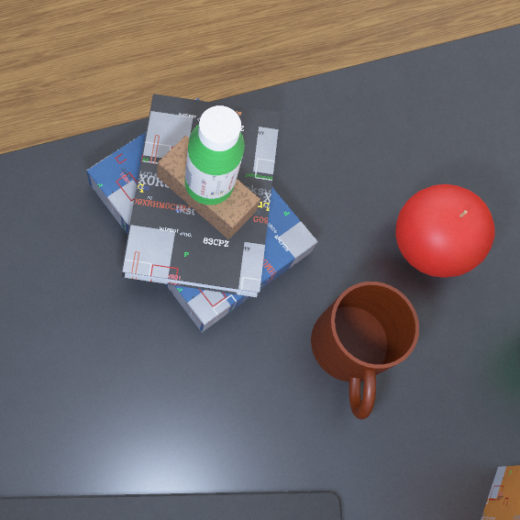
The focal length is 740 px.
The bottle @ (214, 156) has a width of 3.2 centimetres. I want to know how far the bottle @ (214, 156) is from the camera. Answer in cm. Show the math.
Physical size ≈ 3.2 cm, as given
Edges: (188, 150), (240, 160)
Apparent size = sqrt((240 - 188)^2 + (160 - 150)^2) = 53 px
Depth = focal length * physical size / apparent size = 740 * 3.2 / 53 = 44.7 cm
